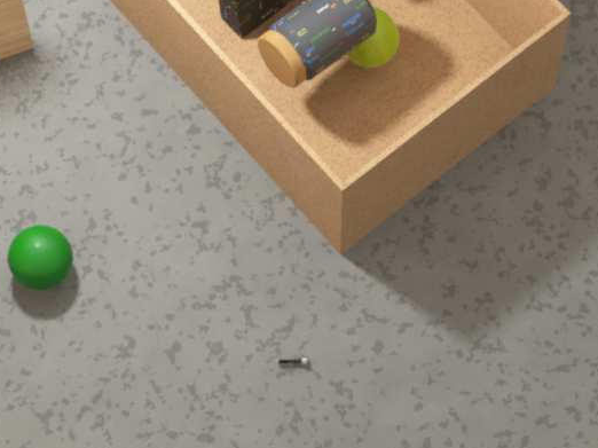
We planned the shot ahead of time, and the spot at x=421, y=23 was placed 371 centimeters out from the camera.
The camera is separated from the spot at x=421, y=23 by 371 centimeters.
